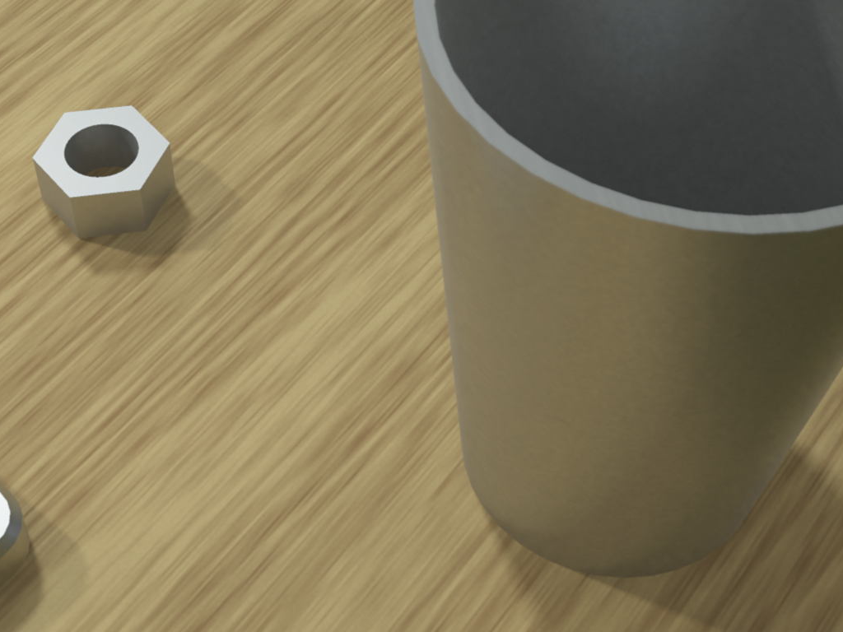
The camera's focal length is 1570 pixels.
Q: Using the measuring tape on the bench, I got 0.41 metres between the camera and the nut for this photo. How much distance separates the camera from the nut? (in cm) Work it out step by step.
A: Distance: about 41.0 cm, as given
So the depth is 41.0 cm.
